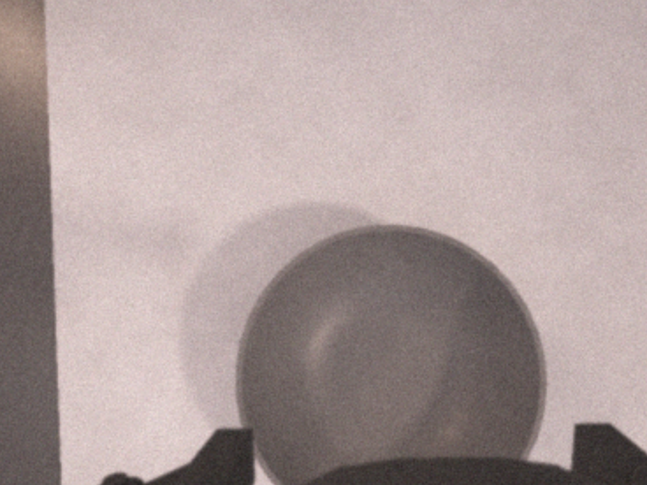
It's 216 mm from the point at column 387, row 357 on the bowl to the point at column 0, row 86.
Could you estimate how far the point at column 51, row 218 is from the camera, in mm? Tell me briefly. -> The depth is 248 mm.
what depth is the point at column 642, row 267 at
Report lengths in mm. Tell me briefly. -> It's 222 mm away.
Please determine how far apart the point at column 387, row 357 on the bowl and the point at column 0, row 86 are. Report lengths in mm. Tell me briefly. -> You said it's 216 mm.
